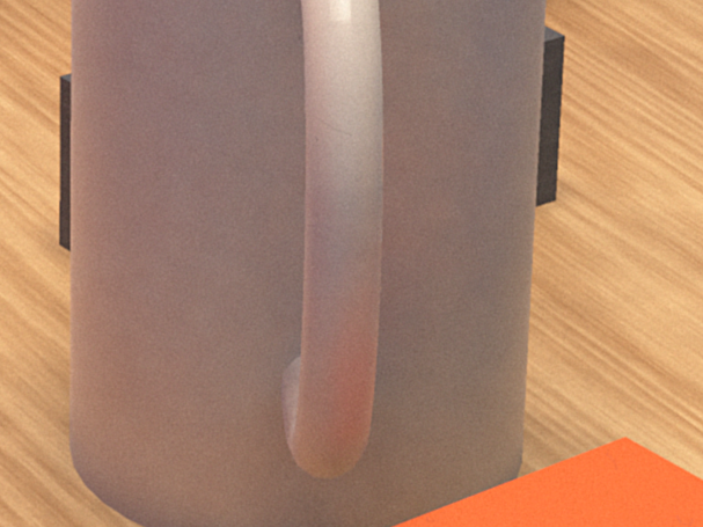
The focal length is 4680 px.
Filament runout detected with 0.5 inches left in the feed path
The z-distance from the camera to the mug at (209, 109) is 24.4 inches.
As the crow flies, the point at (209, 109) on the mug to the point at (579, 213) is 5.6 inches.
